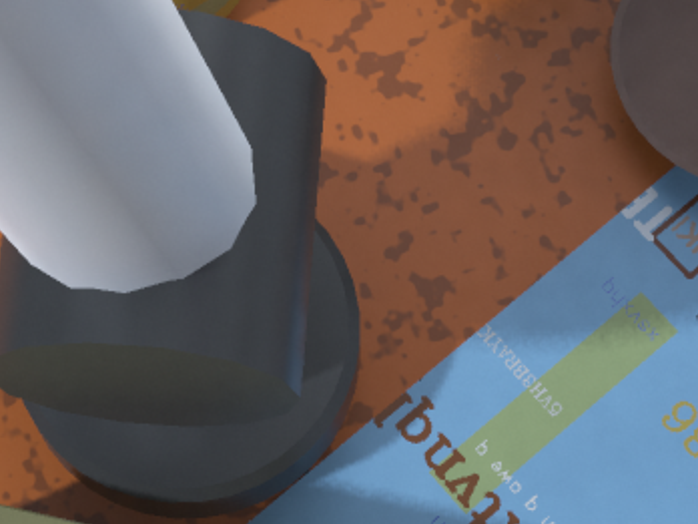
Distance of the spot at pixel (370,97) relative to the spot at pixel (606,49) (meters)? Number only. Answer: 0.09
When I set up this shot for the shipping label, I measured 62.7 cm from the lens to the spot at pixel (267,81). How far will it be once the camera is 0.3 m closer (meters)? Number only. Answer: 0.327
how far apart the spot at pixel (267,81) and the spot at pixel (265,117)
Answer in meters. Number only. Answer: 0.011
